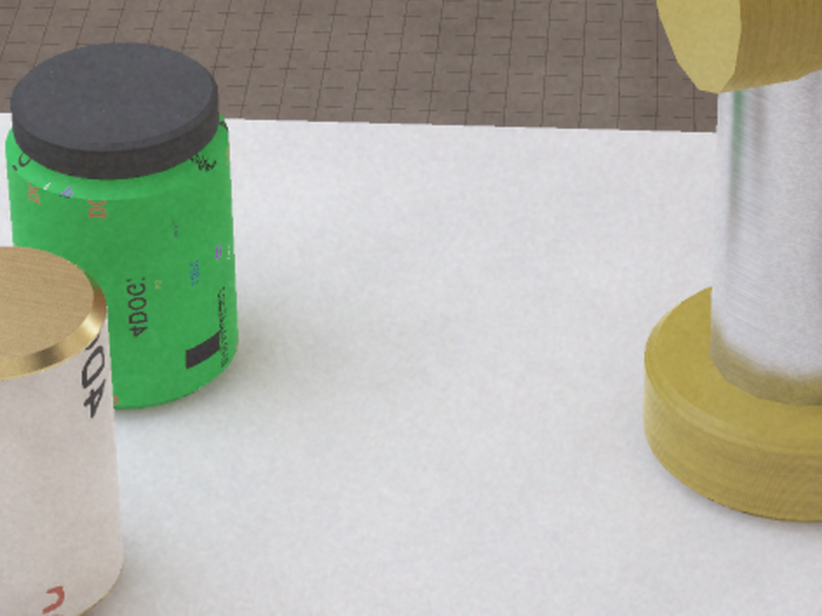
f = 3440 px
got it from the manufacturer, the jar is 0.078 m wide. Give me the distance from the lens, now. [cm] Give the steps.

Physical size = 7.8 cm (as stated)
Opposite edges: (13, 231), (232, 220)
Apparent size = √((232 - 13)² + (231 - 220)²) = 219 px
Distance = focal length × physical size / apparent size = 3440 × 7.8 / 219 = 122.5 cm
